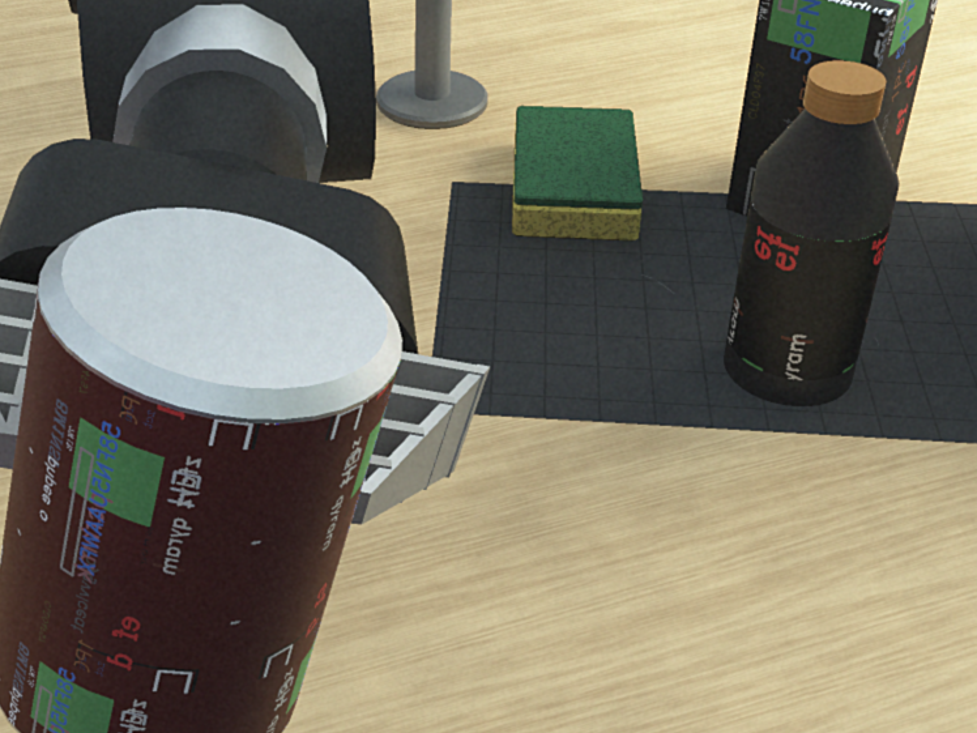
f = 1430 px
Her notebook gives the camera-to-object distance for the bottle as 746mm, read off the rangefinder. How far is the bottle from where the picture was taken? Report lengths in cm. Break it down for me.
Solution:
Depth = 74.6 cm (as stated)
There's nothing to calculate: the depth is 74.6 cm.
